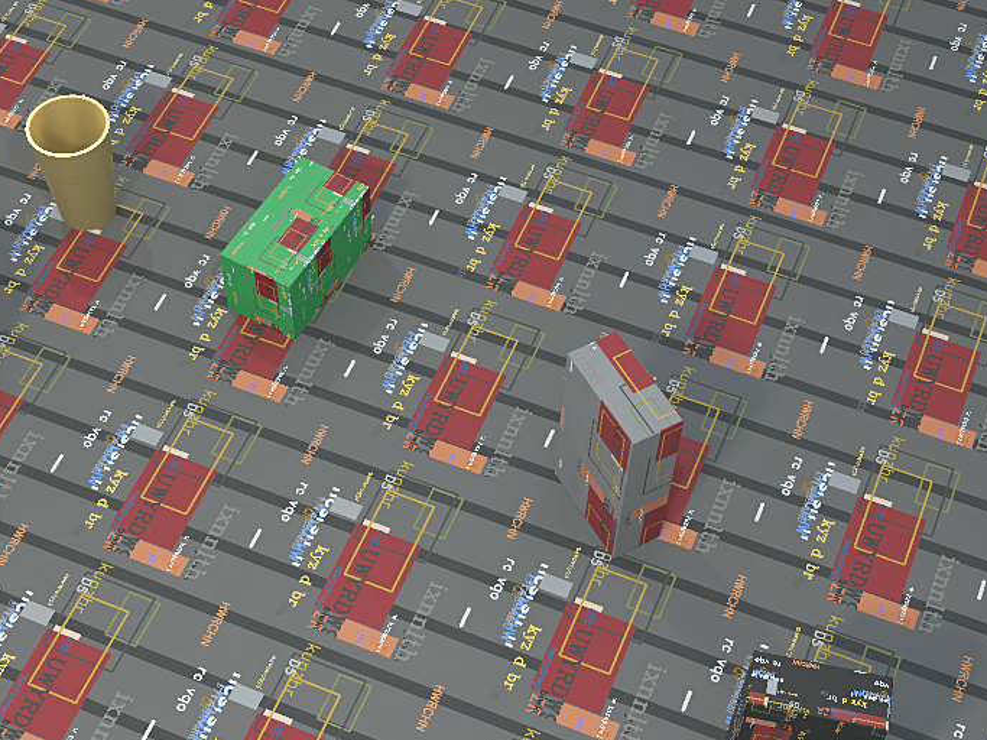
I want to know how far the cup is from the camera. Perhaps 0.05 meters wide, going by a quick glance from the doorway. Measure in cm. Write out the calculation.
Real size ≈ 5.9 cm
Endpoints: (40, 166), (111, 160)
Size in pixels = √((111 - 40)² + (166 - 160)²) = 71 px
Focal length ≈ 1780 px
Depth = focal length × real size / size in pixels = 1780 × 5.9 / 71 = 147.9 cm
